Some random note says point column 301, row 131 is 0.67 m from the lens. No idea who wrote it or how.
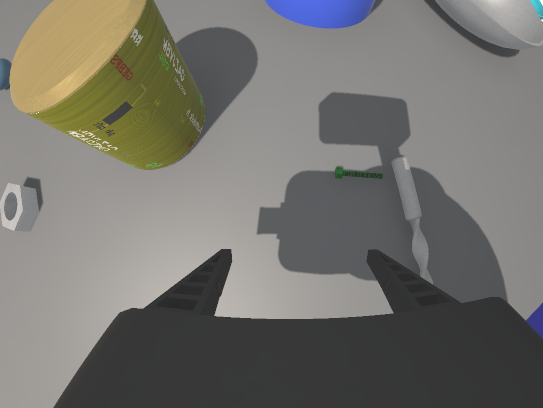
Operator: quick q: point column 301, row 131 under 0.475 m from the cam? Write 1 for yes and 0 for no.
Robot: 1
